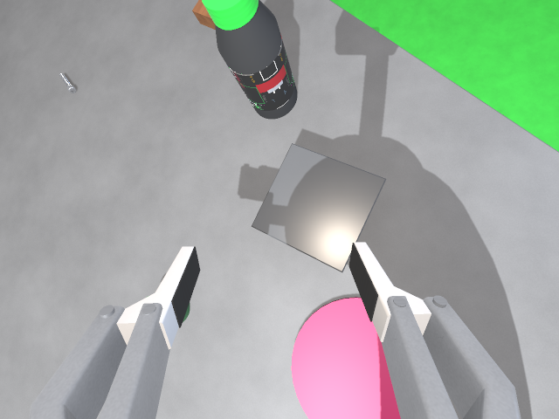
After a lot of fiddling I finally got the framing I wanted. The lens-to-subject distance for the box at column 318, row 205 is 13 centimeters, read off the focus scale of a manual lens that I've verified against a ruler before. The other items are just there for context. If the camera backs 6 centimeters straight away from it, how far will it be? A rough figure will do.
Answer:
It works out to 19 centimeters.
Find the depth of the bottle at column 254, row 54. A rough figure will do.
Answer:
The depth is 12 centimeters.
